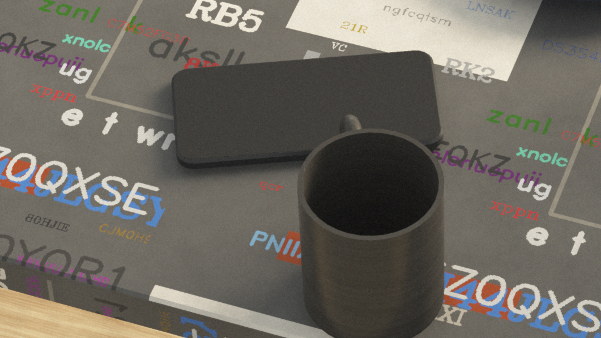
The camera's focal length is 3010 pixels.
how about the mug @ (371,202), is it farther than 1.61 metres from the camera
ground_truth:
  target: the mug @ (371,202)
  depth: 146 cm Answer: no
